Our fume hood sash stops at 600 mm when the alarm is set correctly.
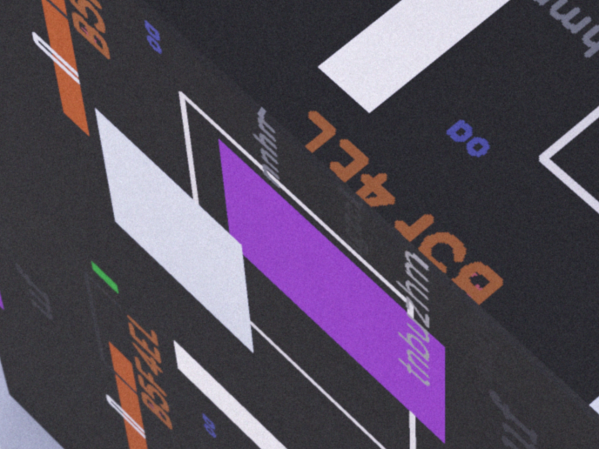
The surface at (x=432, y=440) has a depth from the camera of 444 mm.
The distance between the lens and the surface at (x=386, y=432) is 458 mm.
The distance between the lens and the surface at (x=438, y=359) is 421 mm.
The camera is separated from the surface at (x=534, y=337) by 396 mm.
